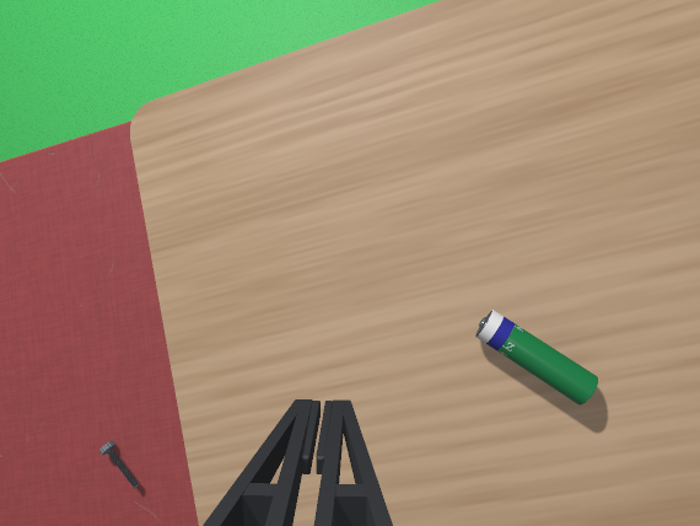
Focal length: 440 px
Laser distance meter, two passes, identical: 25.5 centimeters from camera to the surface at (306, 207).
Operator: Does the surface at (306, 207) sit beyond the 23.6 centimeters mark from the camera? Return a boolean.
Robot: true
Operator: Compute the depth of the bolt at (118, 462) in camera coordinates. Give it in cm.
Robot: 26.8 centimeters
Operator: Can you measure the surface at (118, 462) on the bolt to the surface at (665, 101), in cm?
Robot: 35.8 centimeters
